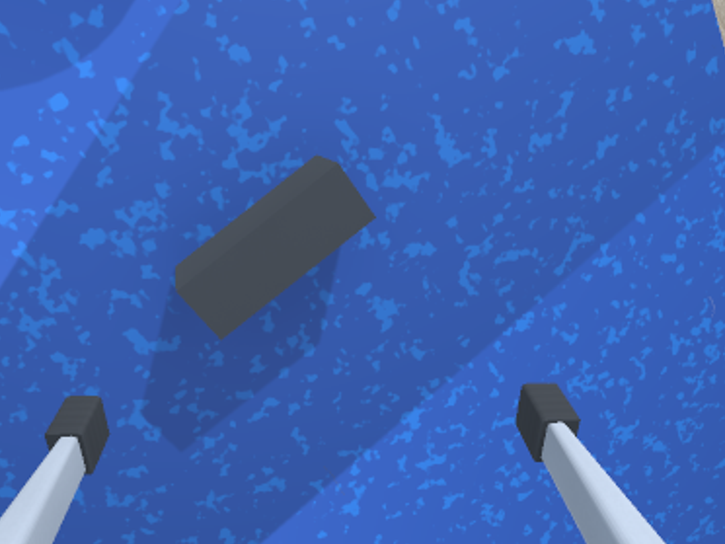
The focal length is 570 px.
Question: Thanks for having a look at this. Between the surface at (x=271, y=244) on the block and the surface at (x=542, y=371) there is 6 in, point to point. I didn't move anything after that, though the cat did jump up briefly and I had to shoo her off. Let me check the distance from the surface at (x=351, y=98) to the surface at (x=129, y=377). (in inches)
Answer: ~5.2 in

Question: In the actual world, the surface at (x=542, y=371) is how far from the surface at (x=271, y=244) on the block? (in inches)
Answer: 6 in

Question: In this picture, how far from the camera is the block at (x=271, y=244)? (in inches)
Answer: ~7.2 in

